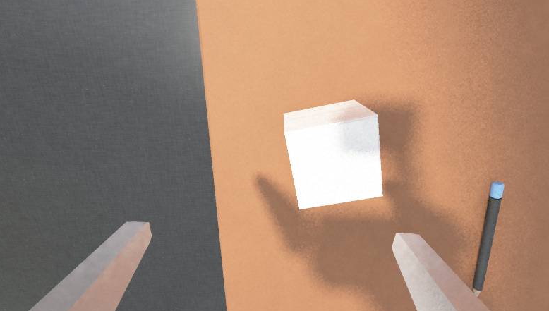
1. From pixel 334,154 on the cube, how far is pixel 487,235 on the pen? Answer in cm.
16.4 centimetres
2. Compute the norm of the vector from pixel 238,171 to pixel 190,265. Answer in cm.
100.8 centimetres
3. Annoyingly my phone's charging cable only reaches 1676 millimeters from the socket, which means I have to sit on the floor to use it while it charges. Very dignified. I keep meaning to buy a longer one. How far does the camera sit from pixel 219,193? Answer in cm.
20.4 centimetres
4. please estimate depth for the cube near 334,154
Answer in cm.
13.8 centimetres
